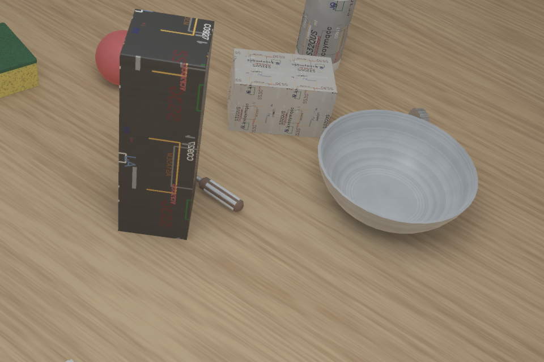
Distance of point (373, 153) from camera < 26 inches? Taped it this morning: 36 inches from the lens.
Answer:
No.
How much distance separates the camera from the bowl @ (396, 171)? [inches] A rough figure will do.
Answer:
Approx. 36 inches.
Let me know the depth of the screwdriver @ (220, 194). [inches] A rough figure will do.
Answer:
Approx. 33 inches.
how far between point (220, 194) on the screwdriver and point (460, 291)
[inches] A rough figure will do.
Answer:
Approx. 11 inches.
